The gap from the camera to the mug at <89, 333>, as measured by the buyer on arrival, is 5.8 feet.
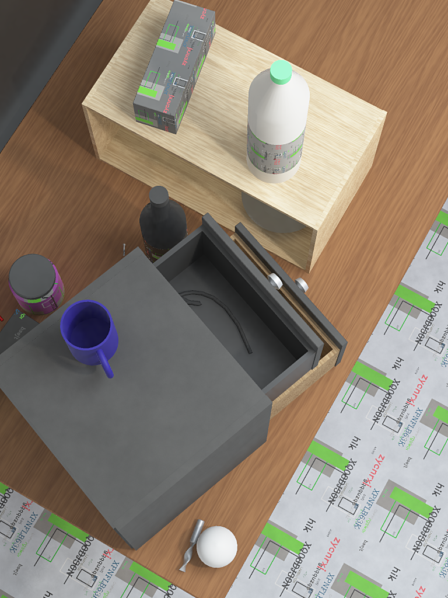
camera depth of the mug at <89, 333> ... 5.8 feet
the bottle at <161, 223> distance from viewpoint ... 6.3 feet
